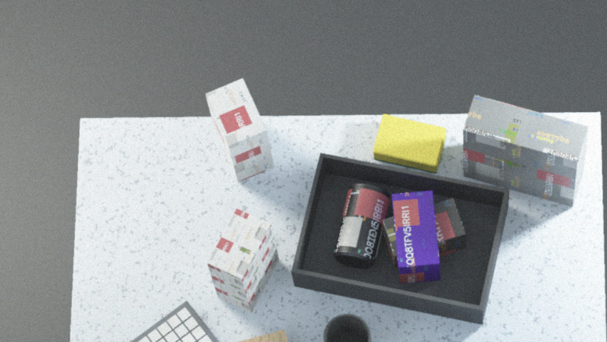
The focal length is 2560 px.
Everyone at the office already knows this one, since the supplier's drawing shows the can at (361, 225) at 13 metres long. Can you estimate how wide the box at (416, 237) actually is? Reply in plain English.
Looks like 0.06 metres.

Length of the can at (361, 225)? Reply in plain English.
13 metres can't be right. It looks like about 0.13 metres.

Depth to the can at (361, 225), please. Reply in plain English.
Roughly 3.97 metres.

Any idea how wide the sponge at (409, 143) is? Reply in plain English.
It's about 0.1 metres across.

